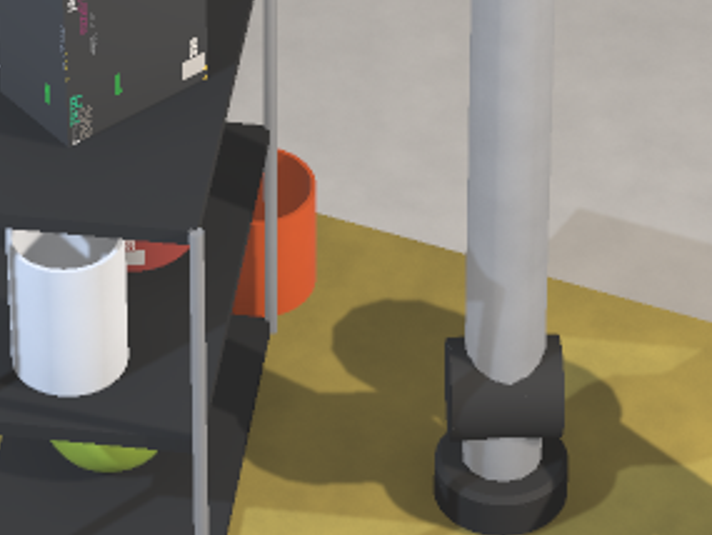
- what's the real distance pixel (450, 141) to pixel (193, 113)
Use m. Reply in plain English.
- I'd say 1.58 metres.
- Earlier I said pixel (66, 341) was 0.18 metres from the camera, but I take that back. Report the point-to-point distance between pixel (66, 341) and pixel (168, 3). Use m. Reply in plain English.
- I'd say 0.21 metres.
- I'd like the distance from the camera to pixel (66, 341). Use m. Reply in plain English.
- Pixel (66, 341) sits about 3 metres away.
